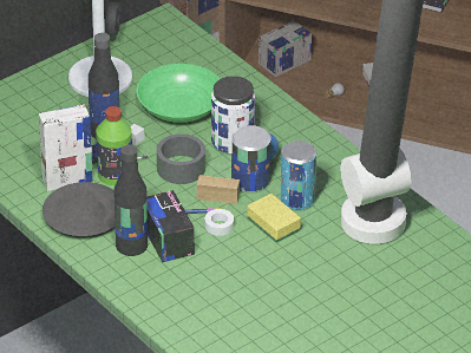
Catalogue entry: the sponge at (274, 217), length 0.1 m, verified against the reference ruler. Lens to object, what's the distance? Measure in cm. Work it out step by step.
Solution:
Actual span = 10.0 cm, as given
Endpoints: (254, 202), (292, 233)
Span in pixels = sqrt((292 - 254)^2 + (233 - 202)^2) = 49 px
Focal length: about 2650 px
Depth = focal length * actual span / span in pixels = 2650 * 10.0 / 49 = 540.8 cm
